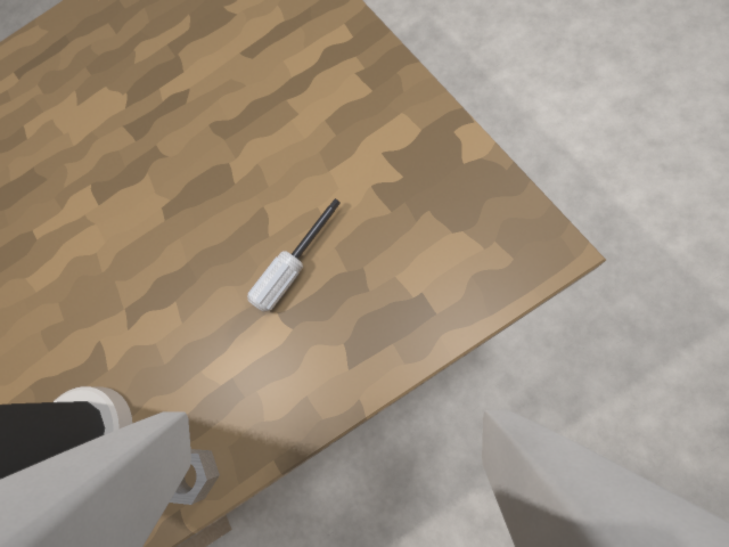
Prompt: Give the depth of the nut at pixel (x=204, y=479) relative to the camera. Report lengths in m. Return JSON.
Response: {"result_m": 0.331}

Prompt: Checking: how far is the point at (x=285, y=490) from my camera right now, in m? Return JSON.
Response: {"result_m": 0.947}

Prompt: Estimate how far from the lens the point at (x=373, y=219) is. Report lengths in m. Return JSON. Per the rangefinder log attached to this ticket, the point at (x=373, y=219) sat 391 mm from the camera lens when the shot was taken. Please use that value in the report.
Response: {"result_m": 0.391}

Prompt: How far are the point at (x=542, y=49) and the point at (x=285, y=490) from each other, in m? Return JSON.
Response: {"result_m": 1.378}

